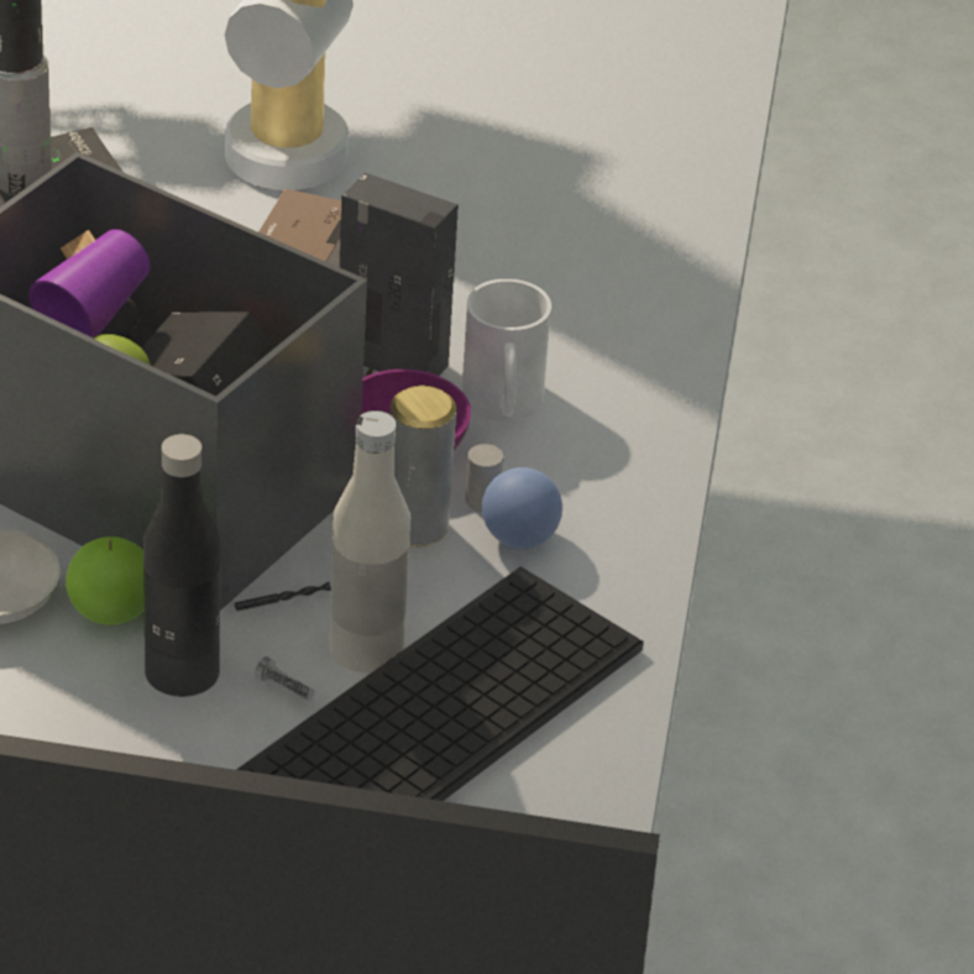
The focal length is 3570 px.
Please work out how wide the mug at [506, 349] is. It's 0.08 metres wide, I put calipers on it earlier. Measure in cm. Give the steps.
Real span = 8.0 cm, as given
No estimate is needed, so the answer is 8.0 cm.
